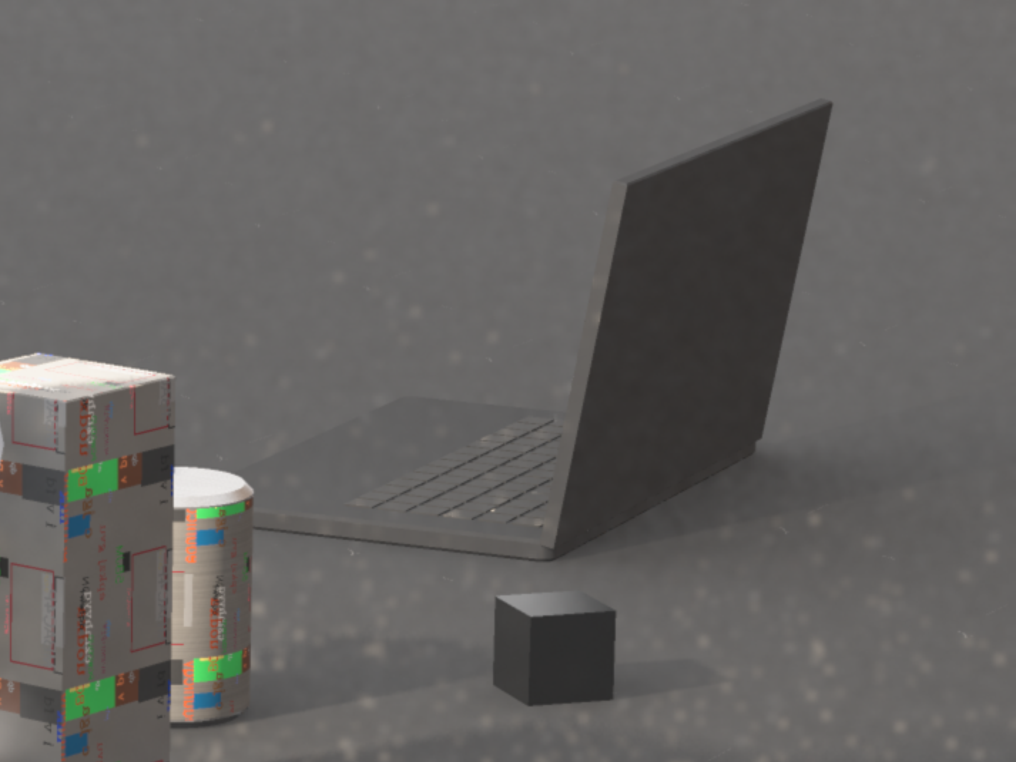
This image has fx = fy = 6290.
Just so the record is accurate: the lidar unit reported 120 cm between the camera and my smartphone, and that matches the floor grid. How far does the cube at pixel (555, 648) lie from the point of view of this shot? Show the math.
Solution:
Real span: about 5.7 cm
Edge pixels: (495, 648), (614, 648)
Apparent span = 614 - 495 = 119 px
Distance = focal length * real span / apparent span = 6290 * 5.7 / 119 = 301.3 cm
